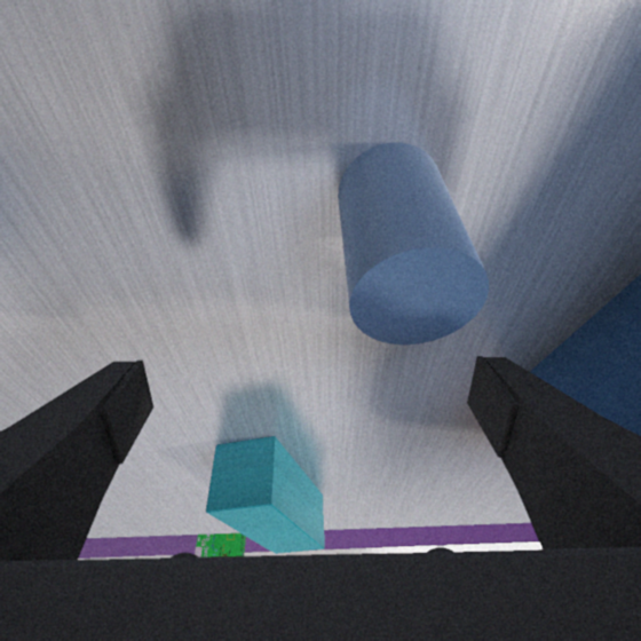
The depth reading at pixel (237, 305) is 14.9 cm.
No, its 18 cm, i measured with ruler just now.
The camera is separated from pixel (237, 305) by 18 cm.
